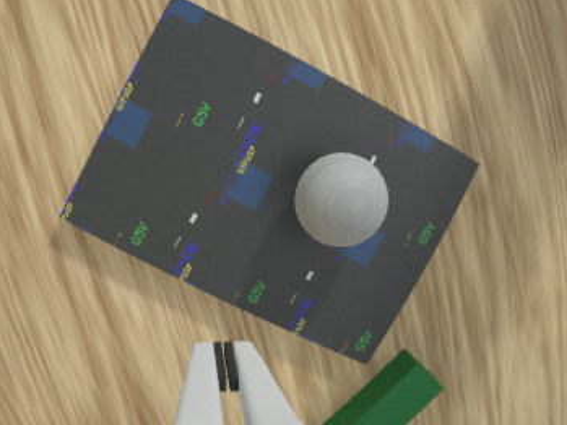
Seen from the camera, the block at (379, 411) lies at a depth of 30 cm.
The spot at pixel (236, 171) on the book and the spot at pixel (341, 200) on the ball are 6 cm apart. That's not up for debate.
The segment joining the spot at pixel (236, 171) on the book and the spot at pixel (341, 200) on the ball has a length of 6 cm.
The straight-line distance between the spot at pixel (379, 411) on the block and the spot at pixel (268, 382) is 20 cm.
